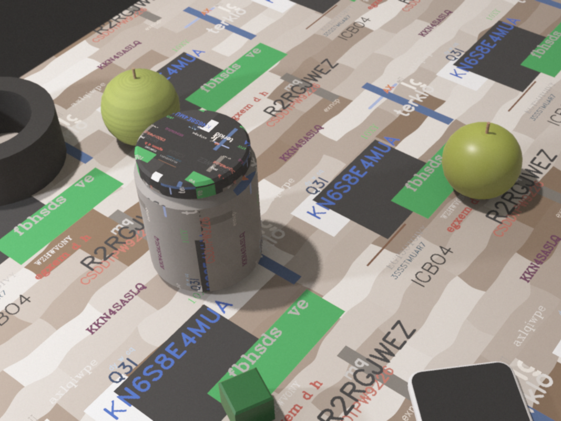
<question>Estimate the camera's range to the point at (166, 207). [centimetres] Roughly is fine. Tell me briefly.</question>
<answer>The camera depth at the point at (166, 207) is 58 centimeters.</answer>
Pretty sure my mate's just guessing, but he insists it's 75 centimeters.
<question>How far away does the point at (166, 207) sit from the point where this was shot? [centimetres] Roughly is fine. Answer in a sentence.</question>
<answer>Seen from the camera, the point at (166, 207) lies at a depth of 58 centimeters.</answer>
